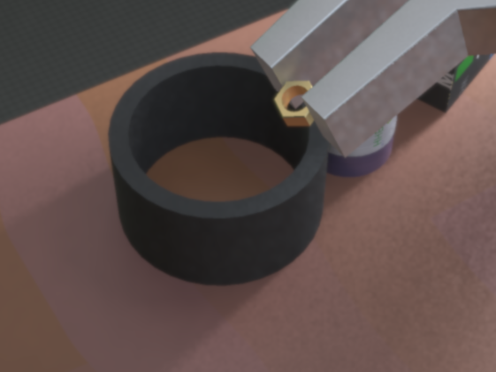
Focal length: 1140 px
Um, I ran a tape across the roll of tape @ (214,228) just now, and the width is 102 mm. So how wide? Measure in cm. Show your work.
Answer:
True size = 10.2 cm (from the question)
There's nothing to calculate: the width is 10.2 cm.
